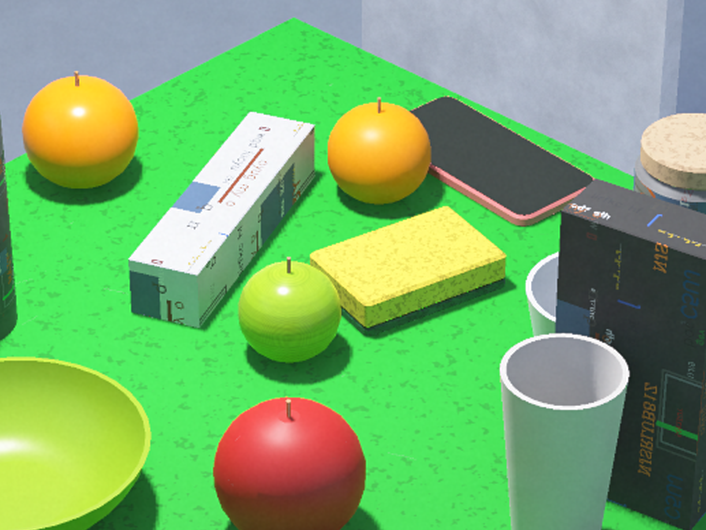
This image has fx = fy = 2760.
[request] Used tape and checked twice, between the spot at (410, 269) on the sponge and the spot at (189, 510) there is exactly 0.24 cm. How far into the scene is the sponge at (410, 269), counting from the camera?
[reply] I'd say 1.67 m.
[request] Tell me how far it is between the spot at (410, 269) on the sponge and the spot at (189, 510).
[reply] It looks closer to 0.24 m, so I'd double-check that 0.24 cm.
